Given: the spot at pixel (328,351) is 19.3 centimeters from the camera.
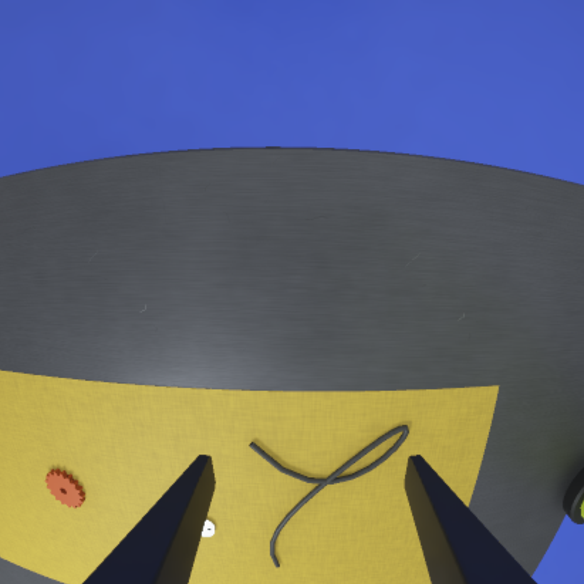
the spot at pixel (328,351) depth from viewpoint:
19.3 centimeters.
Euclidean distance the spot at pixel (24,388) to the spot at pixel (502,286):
31.3 centimeters.
